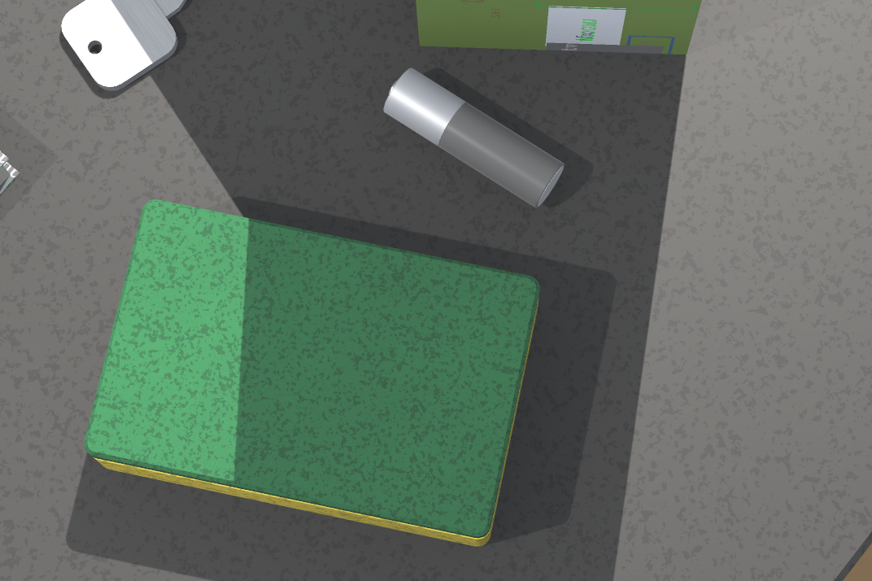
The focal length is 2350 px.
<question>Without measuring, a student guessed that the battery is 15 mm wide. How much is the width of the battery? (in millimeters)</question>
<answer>14 mm.</answer>
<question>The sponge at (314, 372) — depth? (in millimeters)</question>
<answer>603 mm.</answer>
